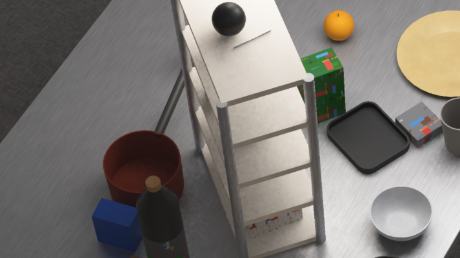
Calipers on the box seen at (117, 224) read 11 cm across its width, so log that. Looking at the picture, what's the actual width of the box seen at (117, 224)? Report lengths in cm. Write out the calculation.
Real size ≈ 11.0 cm (given)
Answer: 11.0 cm
